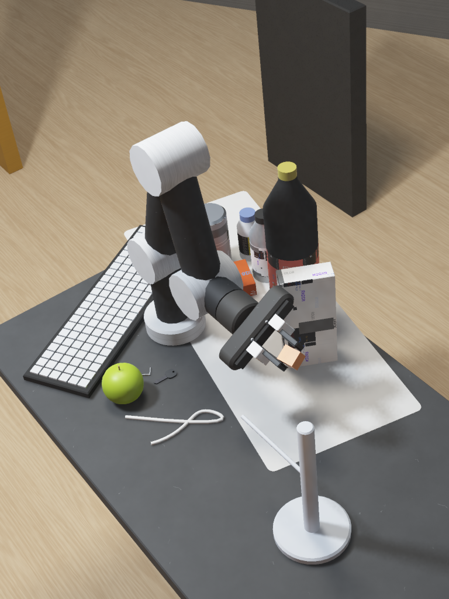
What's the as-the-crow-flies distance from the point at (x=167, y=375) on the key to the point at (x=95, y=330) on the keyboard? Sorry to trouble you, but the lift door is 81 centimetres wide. 17 centimetres
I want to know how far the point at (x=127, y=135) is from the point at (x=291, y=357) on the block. 231 centimetres
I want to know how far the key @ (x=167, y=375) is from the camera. 170 centimetres
